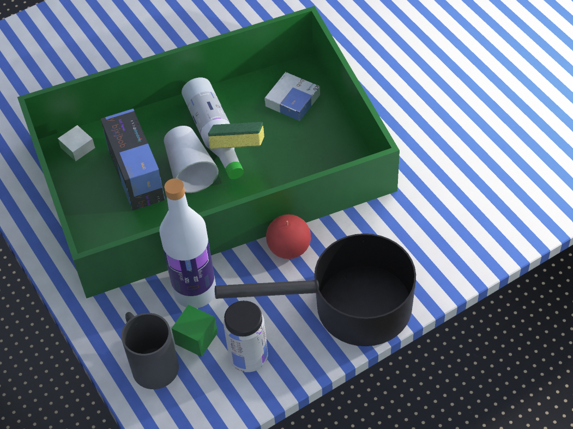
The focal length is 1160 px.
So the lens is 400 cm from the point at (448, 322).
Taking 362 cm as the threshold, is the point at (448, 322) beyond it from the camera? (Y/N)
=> Y
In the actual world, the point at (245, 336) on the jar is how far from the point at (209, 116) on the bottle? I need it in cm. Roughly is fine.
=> 71
